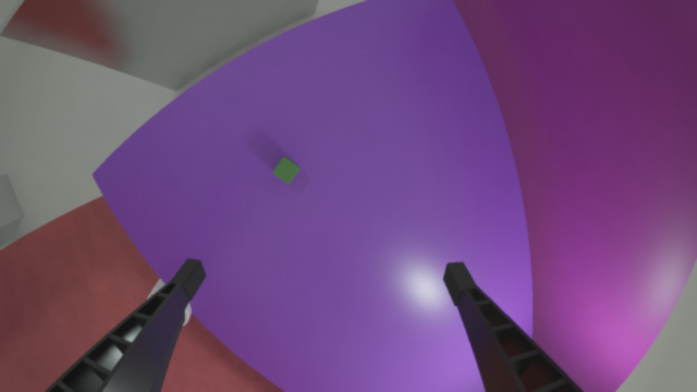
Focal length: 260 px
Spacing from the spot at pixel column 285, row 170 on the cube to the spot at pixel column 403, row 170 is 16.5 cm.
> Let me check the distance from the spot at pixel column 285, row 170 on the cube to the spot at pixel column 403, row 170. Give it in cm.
16.5 cm
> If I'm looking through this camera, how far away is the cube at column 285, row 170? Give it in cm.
30.3 cm
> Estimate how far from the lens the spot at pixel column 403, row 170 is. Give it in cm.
36.7 cm
